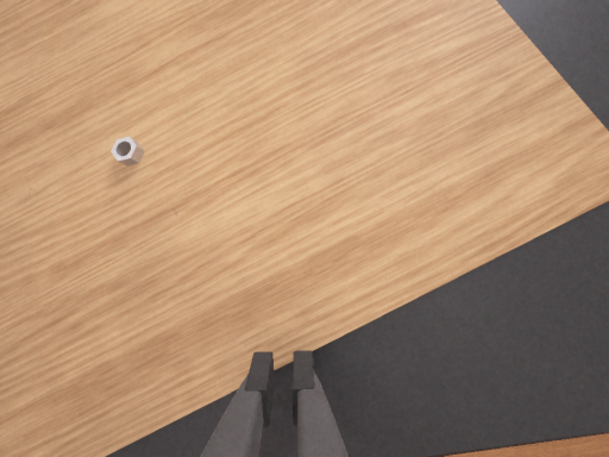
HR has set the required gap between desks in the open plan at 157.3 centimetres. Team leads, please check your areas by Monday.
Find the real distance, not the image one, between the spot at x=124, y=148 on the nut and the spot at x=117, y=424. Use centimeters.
13.8 centimetres.
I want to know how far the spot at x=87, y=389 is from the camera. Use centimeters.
13 centimetres.
